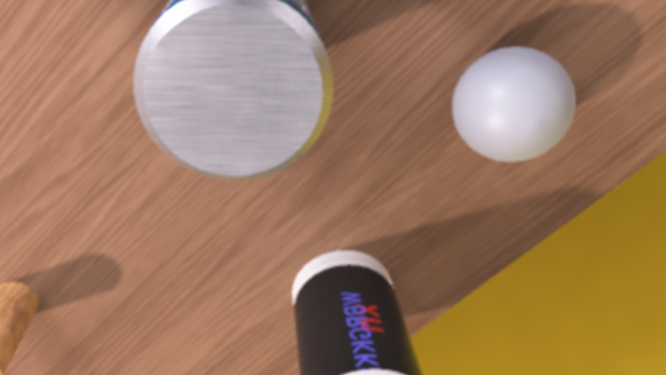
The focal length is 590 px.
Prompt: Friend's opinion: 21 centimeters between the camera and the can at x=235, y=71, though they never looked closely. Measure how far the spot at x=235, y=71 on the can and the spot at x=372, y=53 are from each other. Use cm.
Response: 14 centimeters

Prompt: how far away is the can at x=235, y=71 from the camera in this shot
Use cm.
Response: 18 centimeters

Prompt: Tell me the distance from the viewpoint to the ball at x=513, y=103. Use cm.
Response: 28 centimeters

